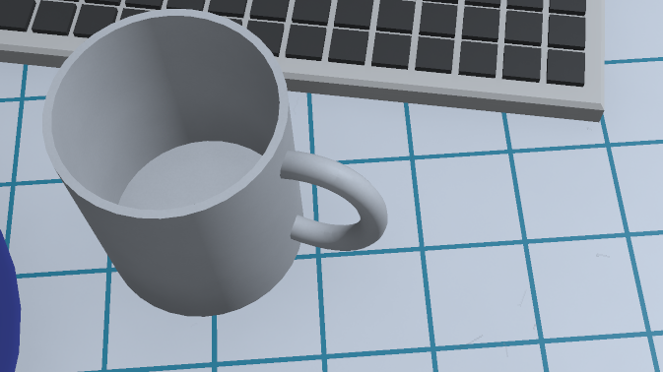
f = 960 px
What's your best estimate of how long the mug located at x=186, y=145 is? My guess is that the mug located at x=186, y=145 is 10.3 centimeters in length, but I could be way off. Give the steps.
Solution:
Distance ≈ 35.5 cm
Edges: (118, 21), (278, 281)
Span in the image = √((278 − 118)² + (281 − 21)²) = 305 px
Actual span = distance × span in the image / focal length = 35.5 × 305 / 960 = 11.3 cm
